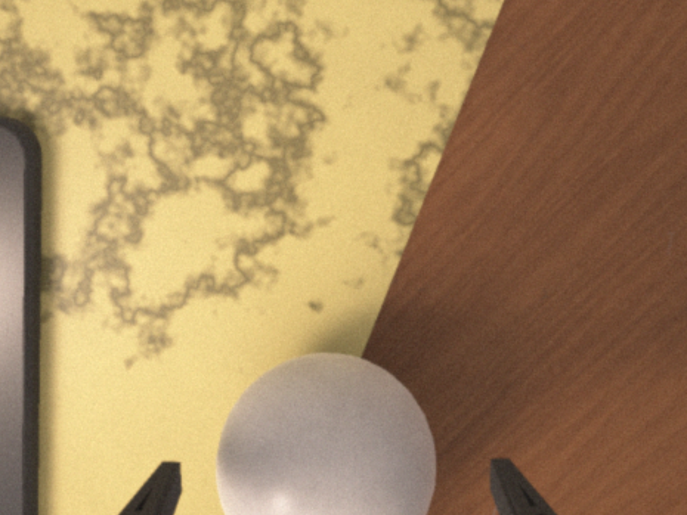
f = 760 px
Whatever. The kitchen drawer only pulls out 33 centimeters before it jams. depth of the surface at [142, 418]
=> It's roughly 22.5 centimeters from the lens.
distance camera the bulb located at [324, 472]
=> It's 16.8 centimeters away.
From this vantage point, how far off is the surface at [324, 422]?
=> It's about 17.2 centimeters away.
